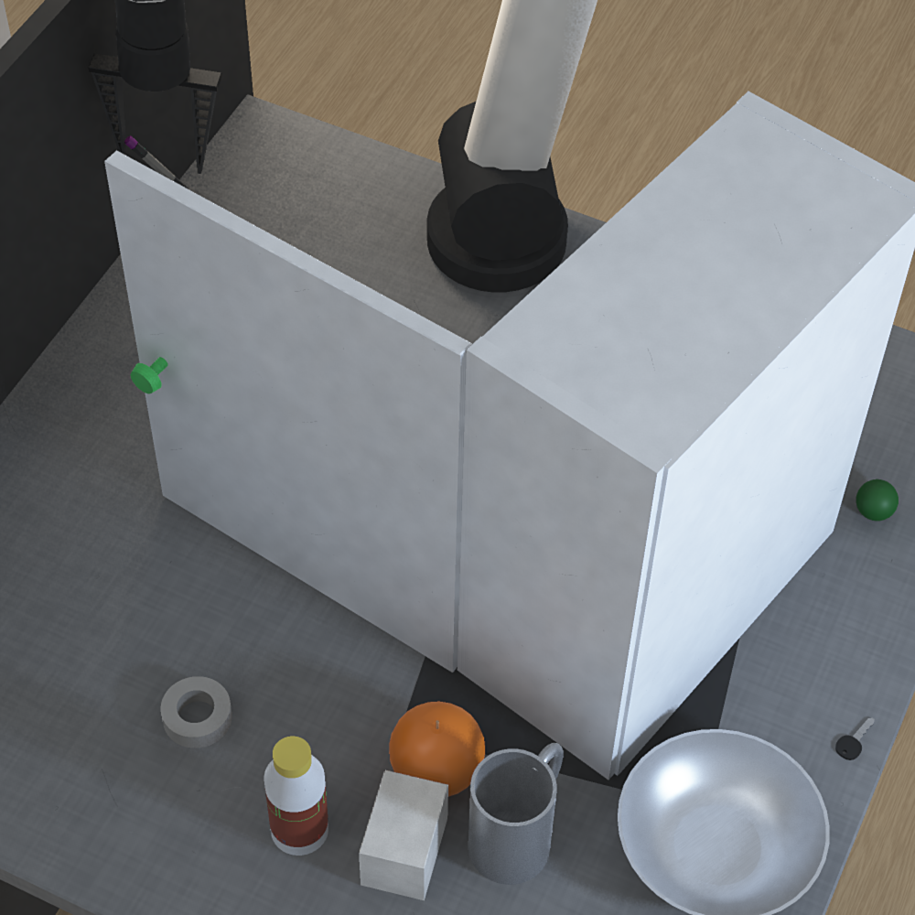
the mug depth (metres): 1.67
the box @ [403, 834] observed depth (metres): 1.61
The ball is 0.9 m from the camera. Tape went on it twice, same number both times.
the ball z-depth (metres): 0.9
